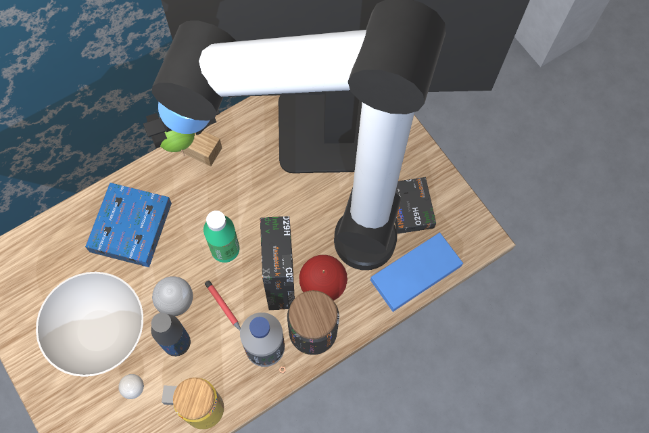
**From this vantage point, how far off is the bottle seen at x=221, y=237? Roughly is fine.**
Approximately 127 cm.

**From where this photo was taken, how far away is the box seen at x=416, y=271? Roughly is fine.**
Close to 135 cm.

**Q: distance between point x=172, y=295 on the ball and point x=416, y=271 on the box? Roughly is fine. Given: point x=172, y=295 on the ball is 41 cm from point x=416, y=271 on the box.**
That's given as 41 cm.

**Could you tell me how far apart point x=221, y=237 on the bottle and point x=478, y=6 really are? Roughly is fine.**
53 cm

